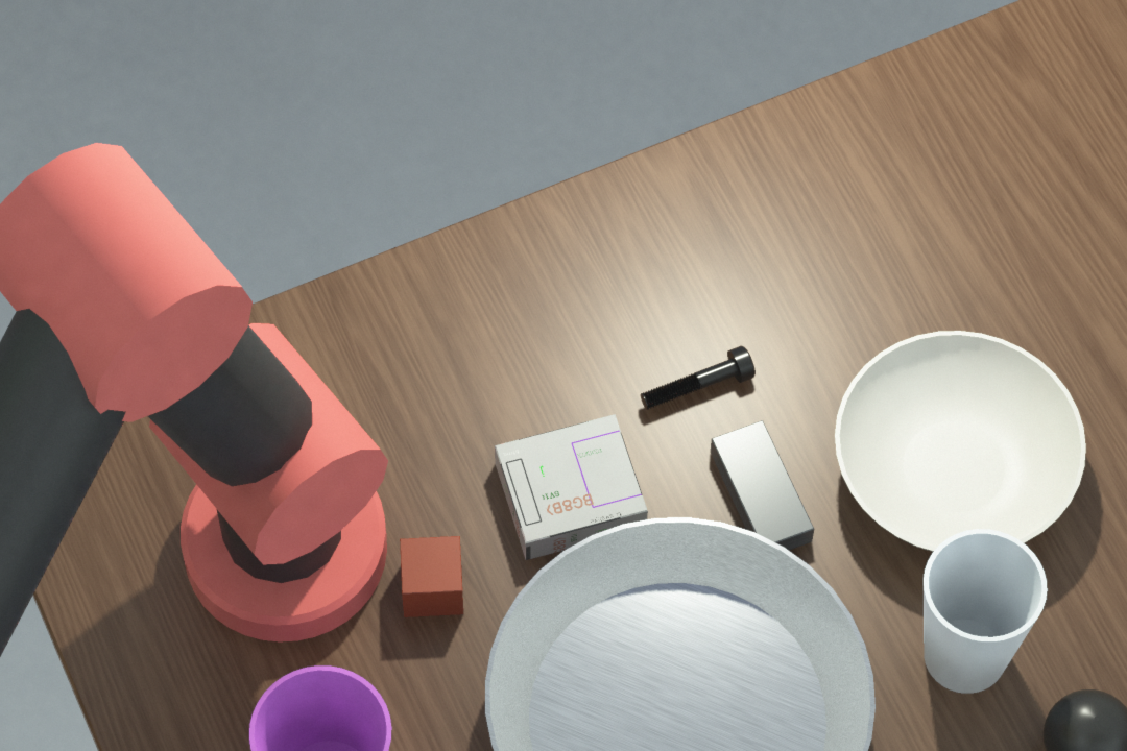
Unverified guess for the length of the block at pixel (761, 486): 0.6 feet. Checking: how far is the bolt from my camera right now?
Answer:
7.3 feet.
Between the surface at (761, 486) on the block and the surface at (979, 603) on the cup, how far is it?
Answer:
0.5 feet.
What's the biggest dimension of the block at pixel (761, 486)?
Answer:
0.3 feet.
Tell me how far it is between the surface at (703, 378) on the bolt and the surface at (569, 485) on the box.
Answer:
0.4 feet.
